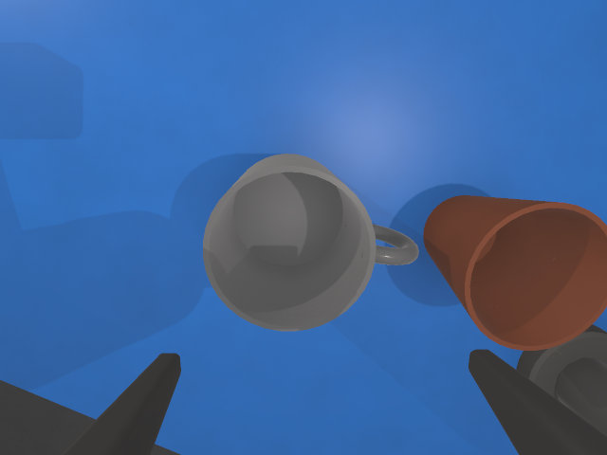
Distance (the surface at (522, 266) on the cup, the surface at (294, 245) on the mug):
16 centimeters
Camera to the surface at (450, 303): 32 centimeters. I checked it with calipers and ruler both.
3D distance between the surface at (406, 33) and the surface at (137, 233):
24 centimeters
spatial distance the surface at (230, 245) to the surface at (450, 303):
19 centimeters
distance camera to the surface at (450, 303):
32 centimeters
